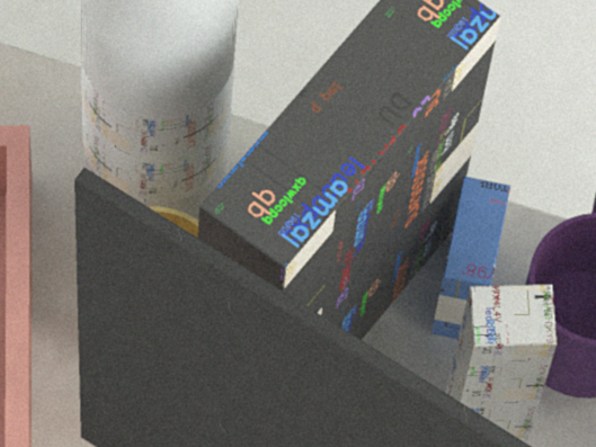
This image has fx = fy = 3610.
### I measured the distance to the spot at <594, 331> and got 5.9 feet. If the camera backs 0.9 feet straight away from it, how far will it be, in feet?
6.8 feet

